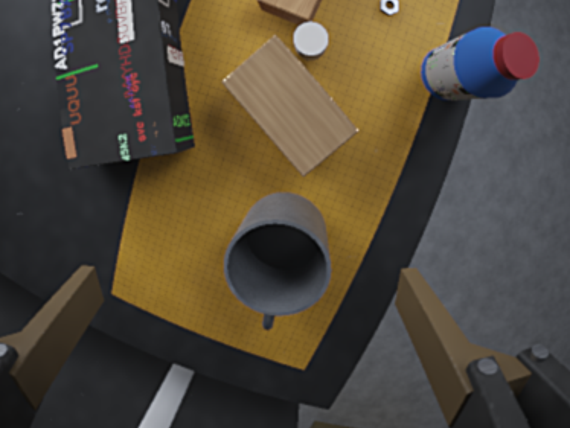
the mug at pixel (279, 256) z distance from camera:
357 mm
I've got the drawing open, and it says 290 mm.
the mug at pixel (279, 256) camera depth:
290 mm
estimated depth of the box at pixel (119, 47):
213 mm
